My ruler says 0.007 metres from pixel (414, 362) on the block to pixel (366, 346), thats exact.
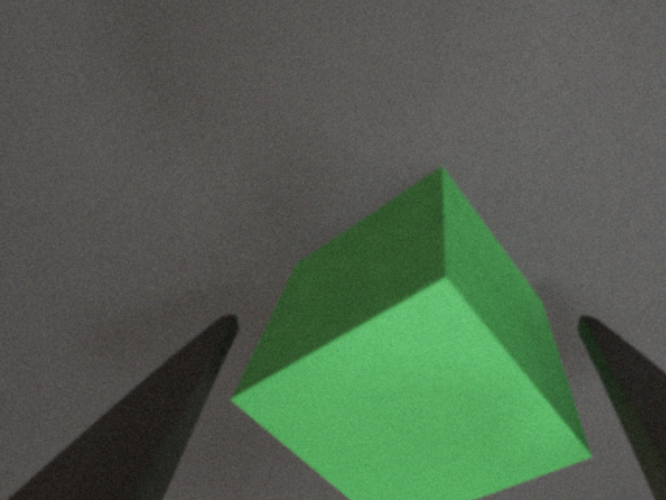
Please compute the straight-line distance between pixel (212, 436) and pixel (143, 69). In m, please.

0.102

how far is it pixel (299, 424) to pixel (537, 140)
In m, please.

0.064

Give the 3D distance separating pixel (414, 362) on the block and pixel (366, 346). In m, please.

0.007

